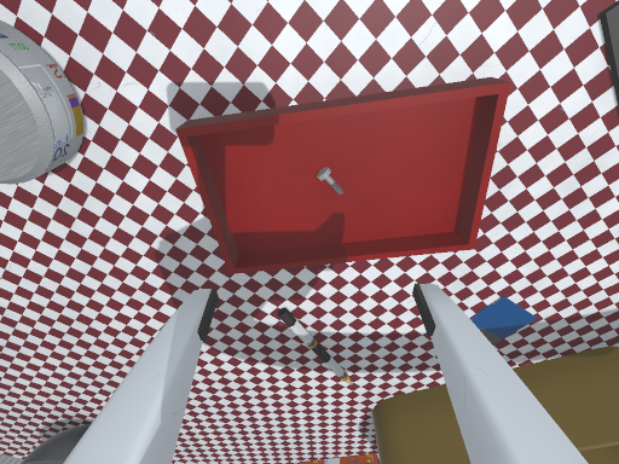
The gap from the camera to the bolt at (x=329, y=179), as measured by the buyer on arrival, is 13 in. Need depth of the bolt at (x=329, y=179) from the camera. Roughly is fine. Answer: 13 in.
